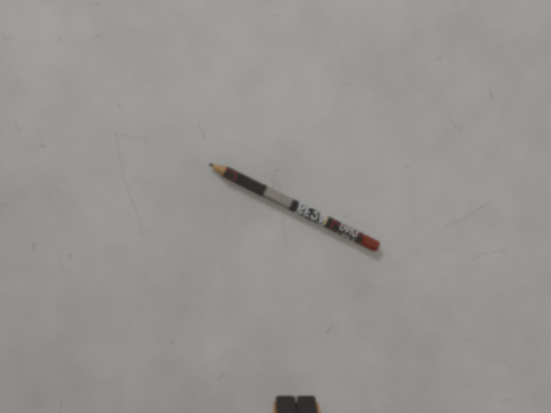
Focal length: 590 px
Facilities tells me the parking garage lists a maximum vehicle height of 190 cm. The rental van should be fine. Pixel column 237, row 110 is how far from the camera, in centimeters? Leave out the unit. 38.2
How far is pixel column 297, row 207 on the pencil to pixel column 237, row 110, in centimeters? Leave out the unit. 7.4
